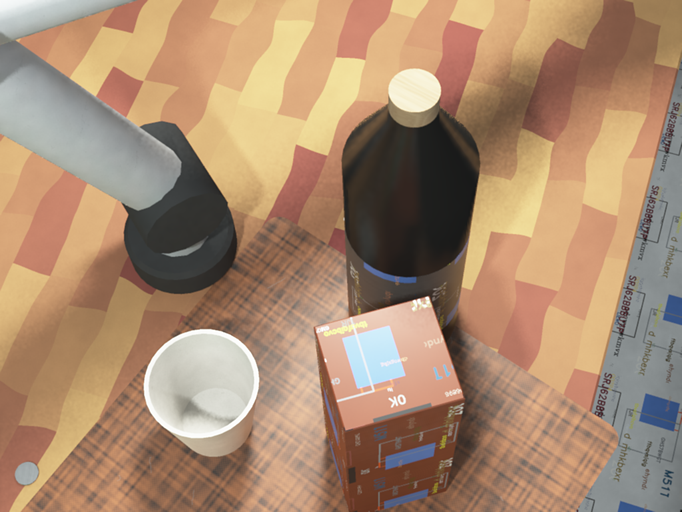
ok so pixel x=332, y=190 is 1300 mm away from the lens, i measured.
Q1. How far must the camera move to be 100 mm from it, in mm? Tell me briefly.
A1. That would be 1200 mm.

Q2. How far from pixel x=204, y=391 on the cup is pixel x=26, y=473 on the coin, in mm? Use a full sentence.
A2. Taking depth into account, pixel x=26, y=473 on the coin and pixel x=204, y=391 on the cup are 193 mm apart.

